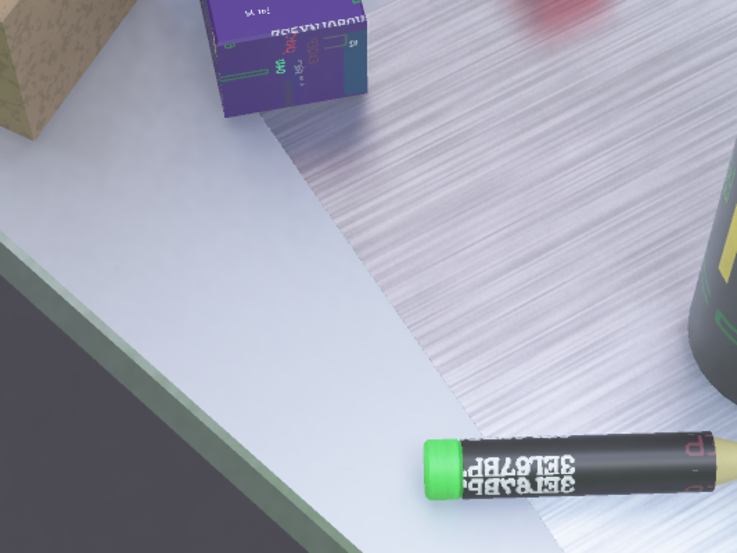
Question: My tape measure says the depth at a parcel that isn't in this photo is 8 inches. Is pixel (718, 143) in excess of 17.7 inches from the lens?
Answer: Yes.

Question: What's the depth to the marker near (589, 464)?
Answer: 20.1 inches.

